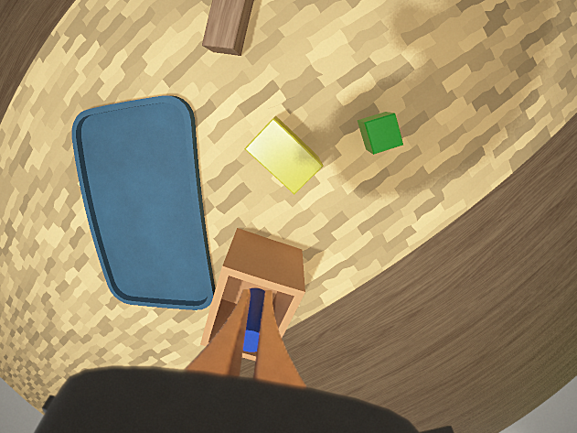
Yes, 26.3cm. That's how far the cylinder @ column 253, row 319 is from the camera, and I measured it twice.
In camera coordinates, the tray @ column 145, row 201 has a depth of 27.4cm.
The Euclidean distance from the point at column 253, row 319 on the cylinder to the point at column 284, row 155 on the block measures 15.3cm.
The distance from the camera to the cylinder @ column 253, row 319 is 26.3cm.
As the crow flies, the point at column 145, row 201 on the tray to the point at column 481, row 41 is 37.7cm.
